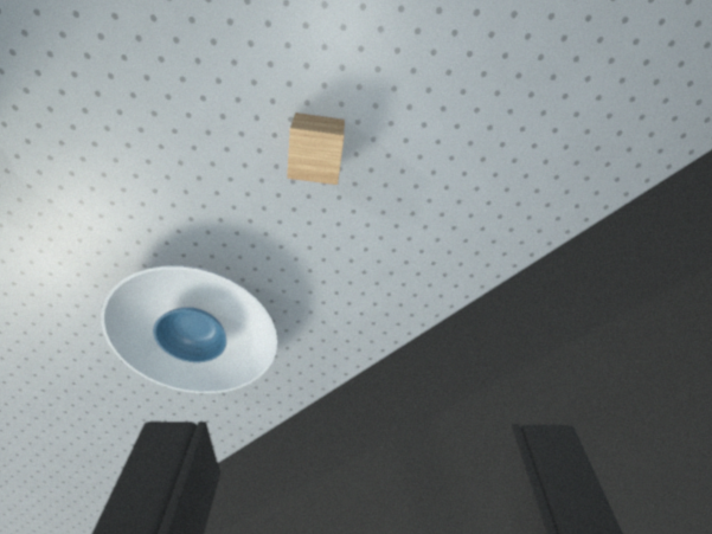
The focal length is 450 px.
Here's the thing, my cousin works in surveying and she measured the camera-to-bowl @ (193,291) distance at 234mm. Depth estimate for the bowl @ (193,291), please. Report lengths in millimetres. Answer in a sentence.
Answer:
It's 234mm, as stated.
